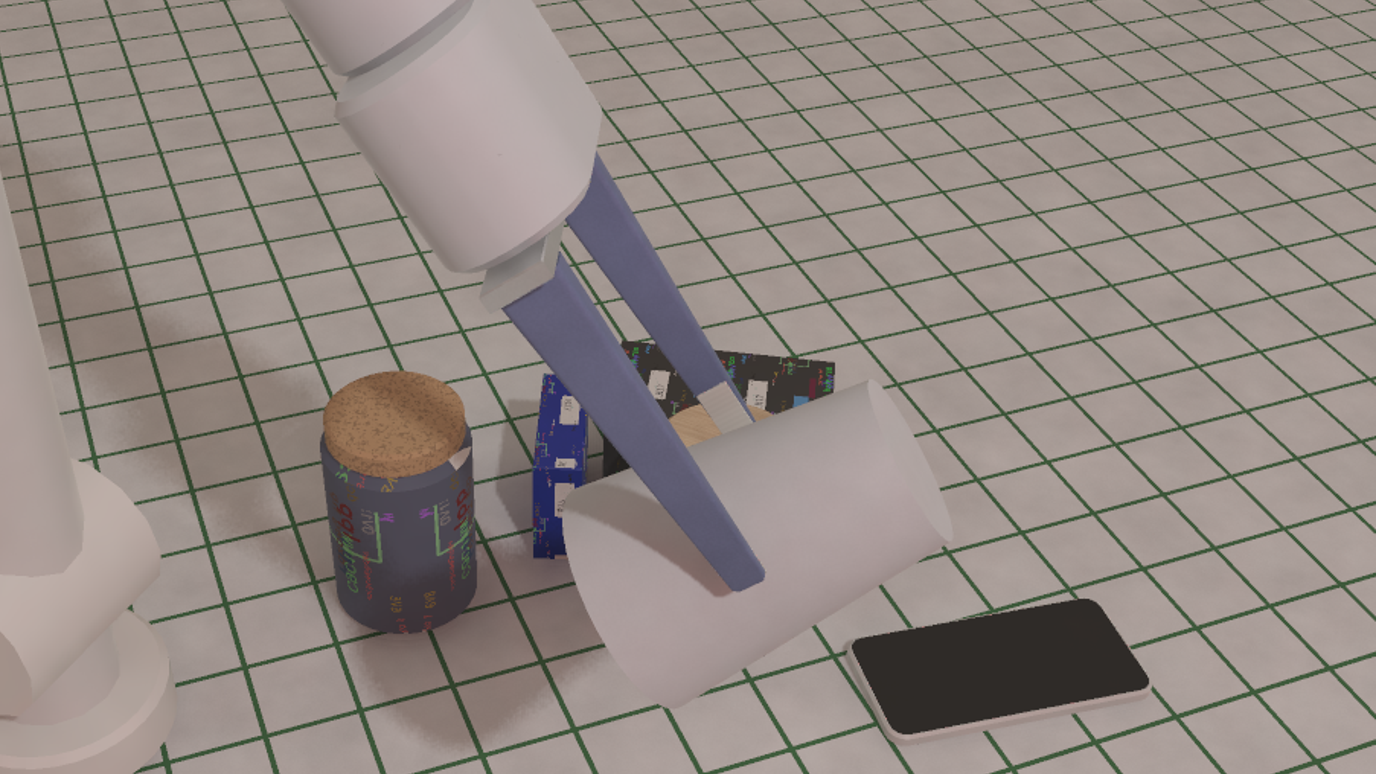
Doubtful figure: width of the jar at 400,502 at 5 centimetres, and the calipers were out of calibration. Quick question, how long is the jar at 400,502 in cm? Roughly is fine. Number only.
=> 14
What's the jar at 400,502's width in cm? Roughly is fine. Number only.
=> 8
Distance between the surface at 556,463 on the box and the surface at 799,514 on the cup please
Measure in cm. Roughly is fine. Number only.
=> 41
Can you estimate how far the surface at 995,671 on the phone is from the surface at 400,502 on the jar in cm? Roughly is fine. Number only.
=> 33
